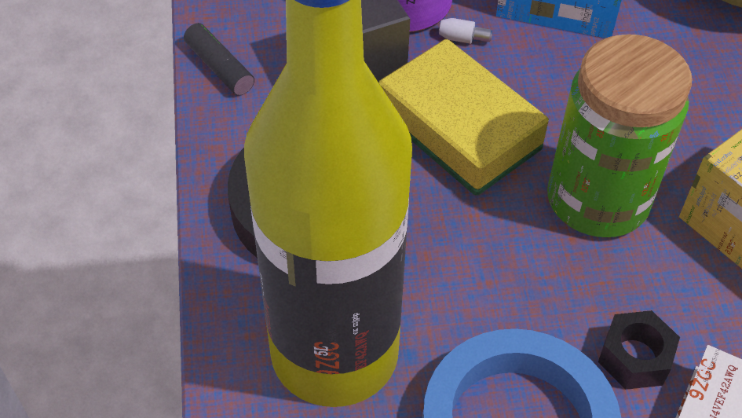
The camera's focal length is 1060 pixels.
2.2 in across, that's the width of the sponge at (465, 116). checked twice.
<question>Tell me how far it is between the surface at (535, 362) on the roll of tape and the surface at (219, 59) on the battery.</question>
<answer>9.8 in</answer>
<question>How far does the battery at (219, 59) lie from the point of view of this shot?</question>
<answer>23.7 in</answer>
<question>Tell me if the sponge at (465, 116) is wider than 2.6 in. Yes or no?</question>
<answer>no</answer>
